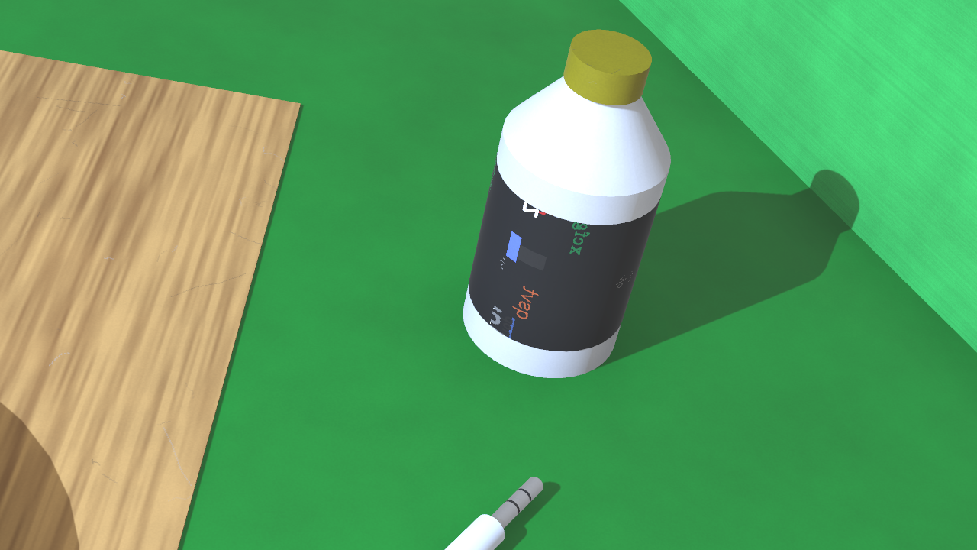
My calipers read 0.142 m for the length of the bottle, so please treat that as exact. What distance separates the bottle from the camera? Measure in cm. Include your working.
Actual span ≈ 14.2 cm (given)
Edge pixels: (517, 371), (621, 33)
Span in the image = sqrt((621 - 517)^2 + (371 - 33)^2) = 354 px
Focal length ≈ 1490 px
Distance = focal length * actual span / span in the image = 1490 * 14.2 / 354 = 59.8 cm
